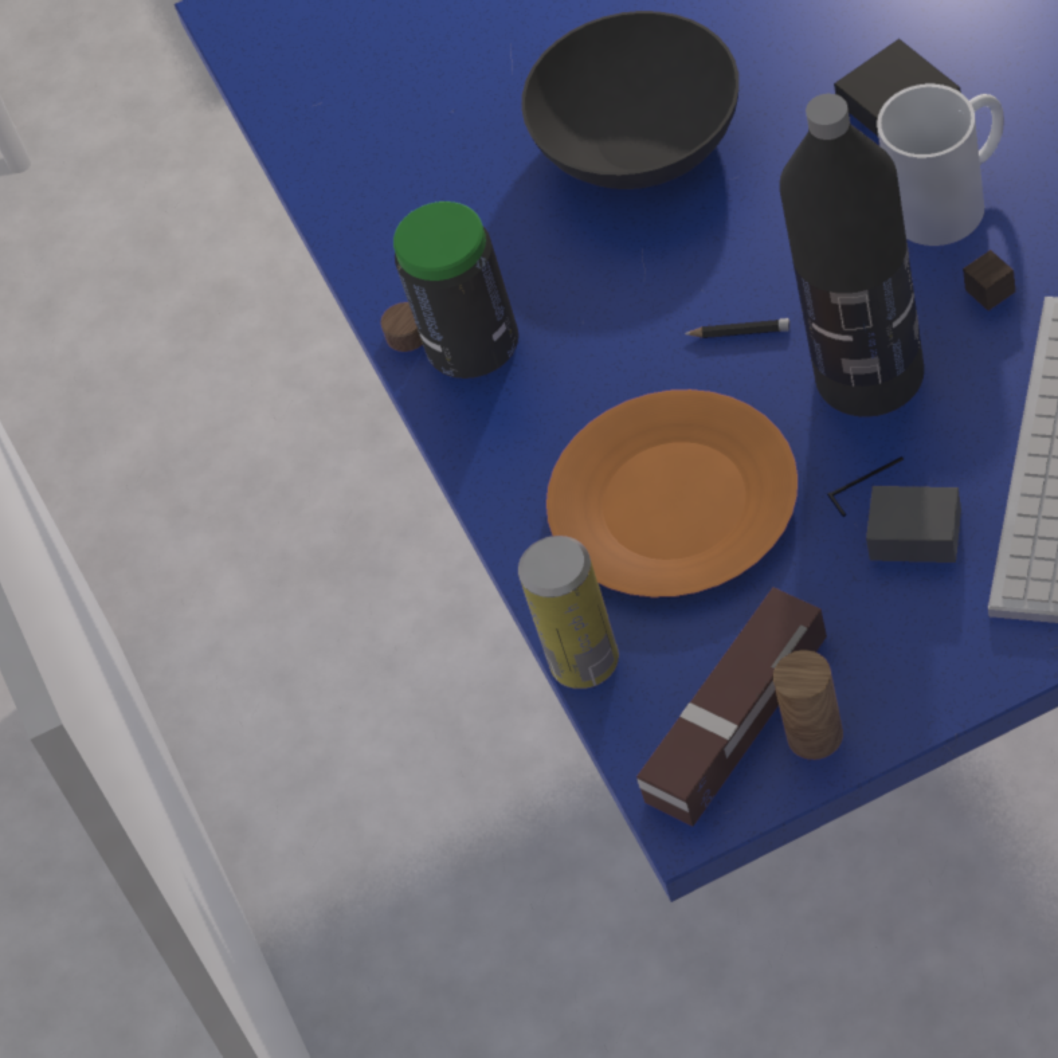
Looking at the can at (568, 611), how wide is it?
approximately 0.05 metres
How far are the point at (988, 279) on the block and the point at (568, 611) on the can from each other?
approximately 0.47 metres
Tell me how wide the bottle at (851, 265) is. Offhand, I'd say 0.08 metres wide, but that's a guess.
approximately 0.09 metres
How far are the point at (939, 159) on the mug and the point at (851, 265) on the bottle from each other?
approximately 0.2 metres
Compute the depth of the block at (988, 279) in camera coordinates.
approximately 2.57 metres
